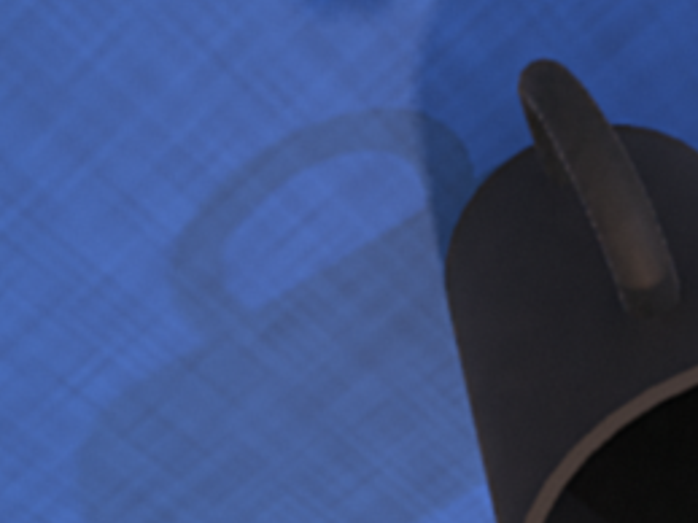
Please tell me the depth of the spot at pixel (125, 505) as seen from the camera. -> 284 mm.
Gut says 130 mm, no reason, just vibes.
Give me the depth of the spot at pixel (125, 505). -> 284 mm.
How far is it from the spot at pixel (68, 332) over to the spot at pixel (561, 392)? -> 157 mm.
